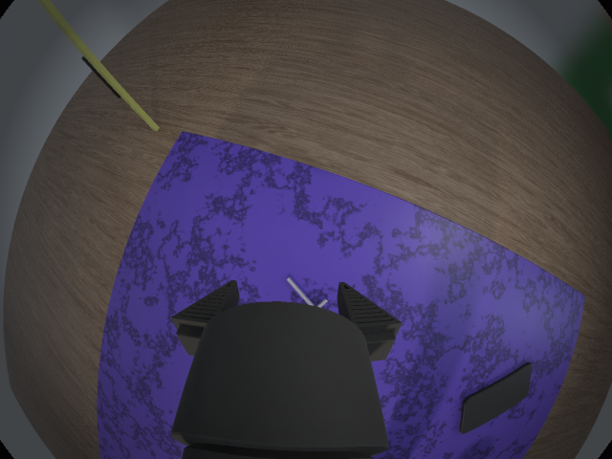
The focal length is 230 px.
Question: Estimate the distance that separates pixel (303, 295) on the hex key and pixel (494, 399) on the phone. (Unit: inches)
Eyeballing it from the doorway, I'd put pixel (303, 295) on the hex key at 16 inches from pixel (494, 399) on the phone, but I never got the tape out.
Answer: 12.9 inches

